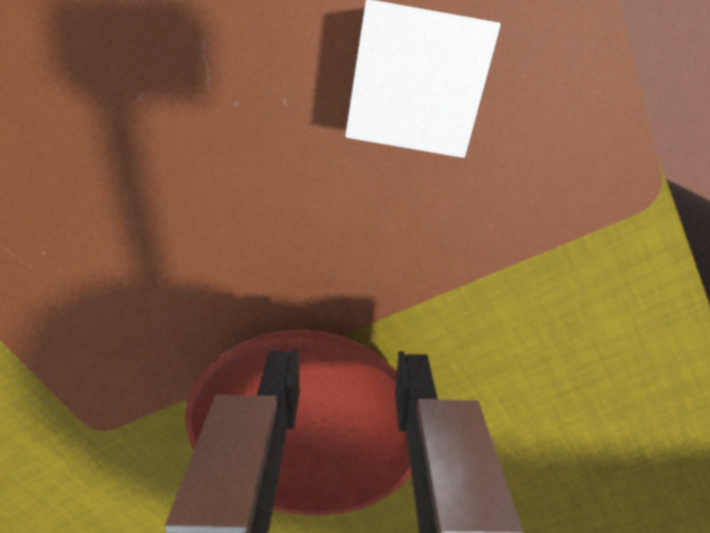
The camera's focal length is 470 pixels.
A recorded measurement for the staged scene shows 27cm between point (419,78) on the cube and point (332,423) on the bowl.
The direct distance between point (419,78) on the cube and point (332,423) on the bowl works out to 27cm.
